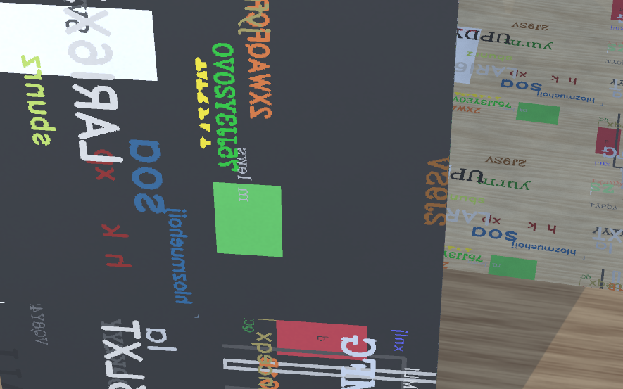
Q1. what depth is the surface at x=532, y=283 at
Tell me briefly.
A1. That's 0.456 m.

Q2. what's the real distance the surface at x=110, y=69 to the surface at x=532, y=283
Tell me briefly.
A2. Estimated: 0.179 m.

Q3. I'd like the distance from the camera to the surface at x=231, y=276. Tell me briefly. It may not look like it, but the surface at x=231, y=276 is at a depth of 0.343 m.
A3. According to the information above, 0.343 m.

